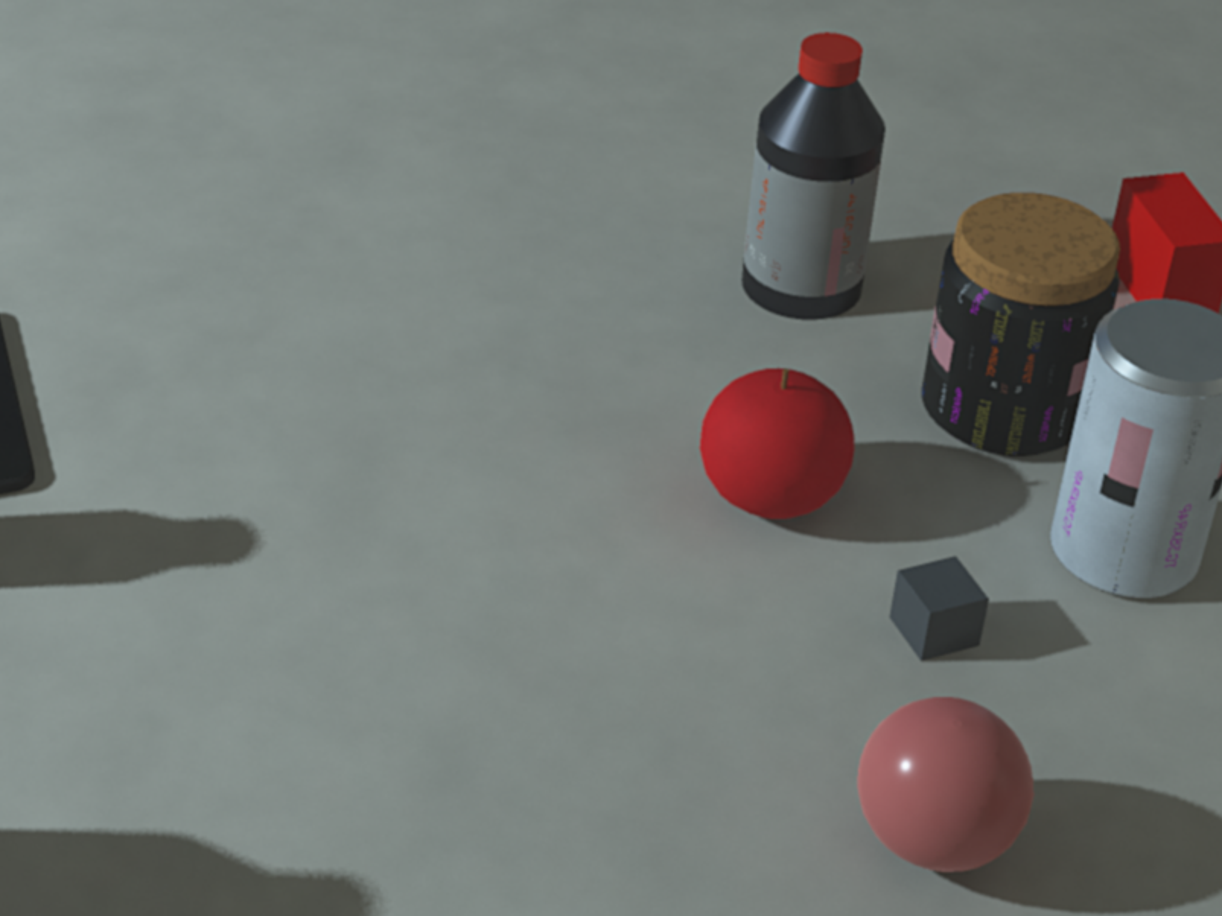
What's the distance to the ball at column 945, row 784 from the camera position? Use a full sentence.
Seen from the camera, the ball at column 945, row 784 lies at a depth of 88 centimetres.

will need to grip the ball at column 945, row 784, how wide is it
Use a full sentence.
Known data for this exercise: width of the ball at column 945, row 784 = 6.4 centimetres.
The ball at column 945, row 784 has a width of 6.4 centimetres.

